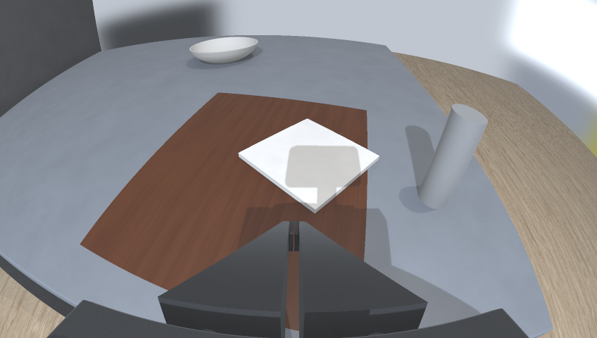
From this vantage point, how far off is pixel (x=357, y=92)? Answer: 39.5 centimeters.
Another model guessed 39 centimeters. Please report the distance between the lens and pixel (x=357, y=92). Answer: 39.5 centimeters.
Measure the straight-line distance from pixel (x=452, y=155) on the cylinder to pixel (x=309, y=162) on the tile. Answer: 12.9 centimeters.
